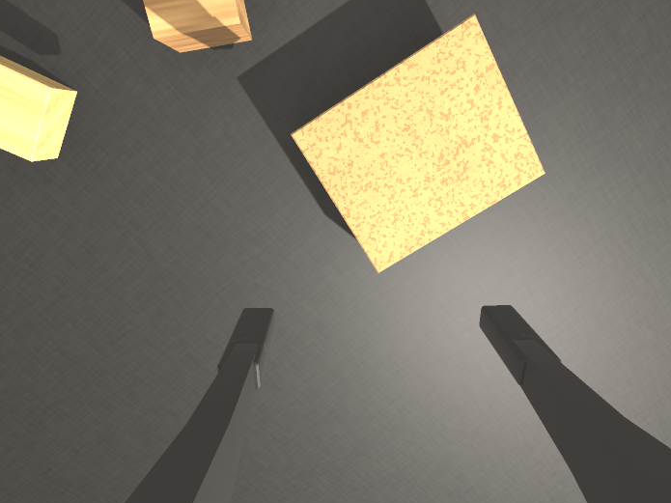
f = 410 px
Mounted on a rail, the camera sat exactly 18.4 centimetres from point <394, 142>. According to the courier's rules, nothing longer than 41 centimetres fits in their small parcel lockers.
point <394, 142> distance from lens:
18.4 centimetres
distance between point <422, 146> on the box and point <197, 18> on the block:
10.9 centimetres
